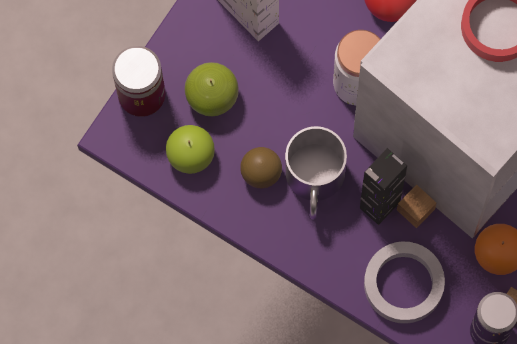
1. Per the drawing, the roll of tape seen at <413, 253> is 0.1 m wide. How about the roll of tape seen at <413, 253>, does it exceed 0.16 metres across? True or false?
False
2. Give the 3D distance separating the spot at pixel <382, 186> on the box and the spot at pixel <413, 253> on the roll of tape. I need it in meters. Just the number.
0.17
